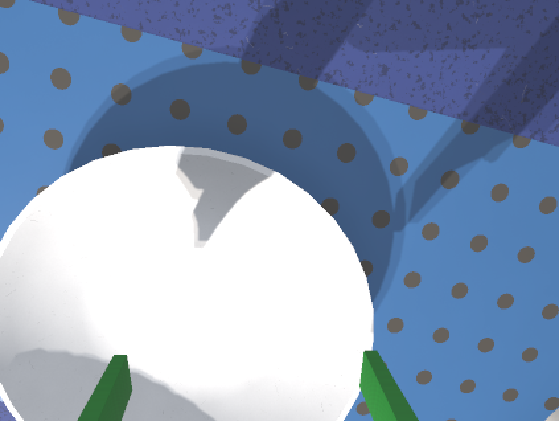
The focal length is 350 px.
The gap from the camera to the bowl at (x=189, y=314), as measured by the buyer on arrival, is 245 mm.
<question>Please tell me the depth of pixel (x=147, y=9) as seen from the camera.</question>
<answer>About 210 mm.</answer>
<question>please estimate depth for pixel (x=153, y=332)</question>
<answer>About 244 mm.</answer>
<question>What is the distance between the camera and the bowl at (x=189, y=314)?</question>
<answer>245 mm.</answer>
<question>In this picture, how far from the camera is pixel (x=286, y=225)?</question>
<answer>About 219 mm.</answer>
